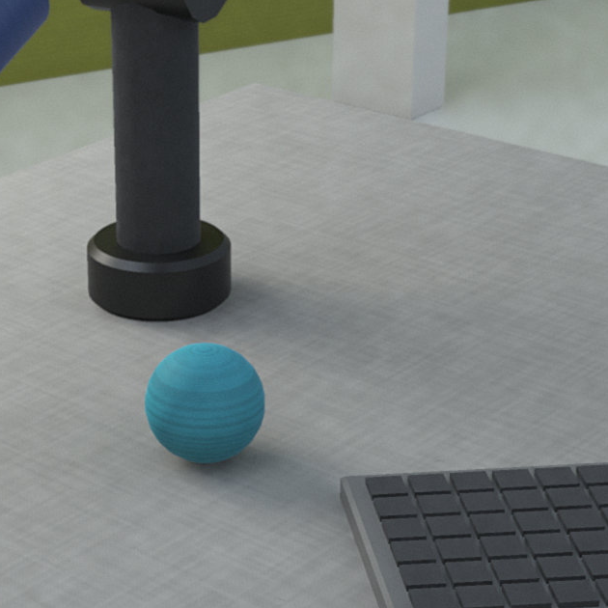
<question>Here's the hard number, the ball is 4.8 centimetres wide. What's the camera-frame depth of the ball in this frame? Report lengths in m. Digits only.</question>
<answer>0.794</answer>
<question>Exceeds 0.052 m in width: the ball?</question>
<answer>No.</answer>
